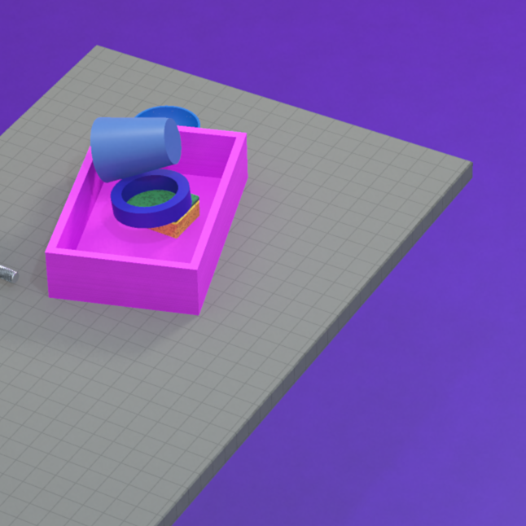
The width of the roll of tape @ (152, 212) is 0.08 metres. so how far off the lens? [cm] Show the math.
True span = 8.0 cm, as given
Edge pixels: (113, 209), (189, 190)
Apparent span = sqrt((189 - 113)^2 + (209 - 190)^2) = 78 px
Focal length ≈ 3250 px
Distance = focal length * true span / apparent span = 3250 * 8.0 / 78 = 333.3 cm
